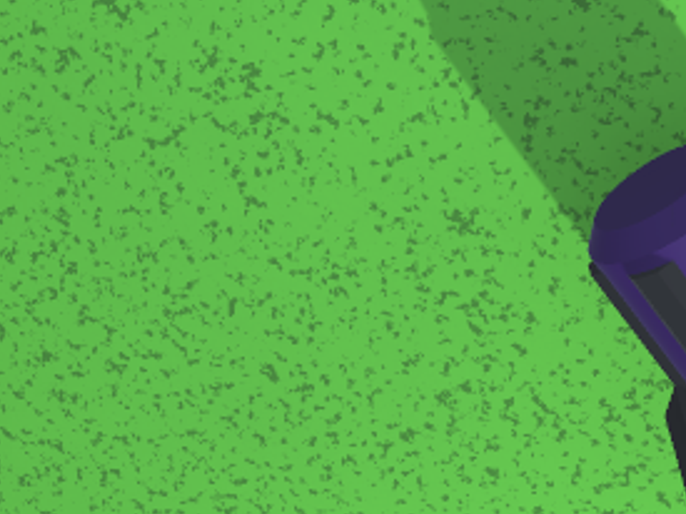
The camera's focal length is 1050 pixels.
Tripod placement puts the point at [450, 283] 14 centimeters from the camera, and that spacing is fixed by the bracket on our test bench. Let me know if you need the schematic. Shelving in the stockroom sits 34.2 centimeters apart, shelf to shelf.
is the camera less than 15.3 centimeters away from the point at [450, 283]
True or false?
true
